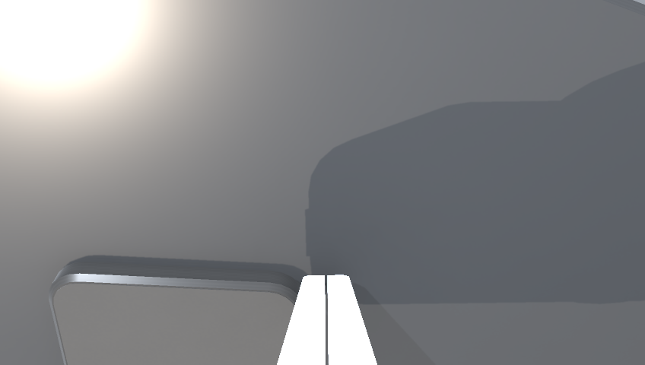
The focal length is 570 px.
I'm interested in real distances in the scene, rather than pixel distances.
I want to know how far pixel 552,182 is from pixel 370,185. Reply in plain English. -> 0.047m or so.
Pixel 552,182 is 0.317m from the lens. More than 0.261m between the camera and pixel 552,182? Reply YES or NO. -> YES.
